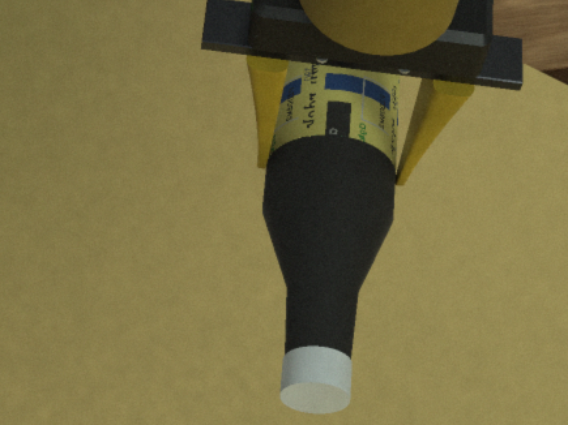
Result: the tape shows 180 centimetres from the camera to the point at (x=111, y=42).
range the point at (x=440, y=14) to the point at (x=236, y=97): 83.3 centimetres
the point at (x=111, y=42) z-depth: 180 centimetres
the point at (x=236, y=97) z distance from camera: 168.6 centimetres
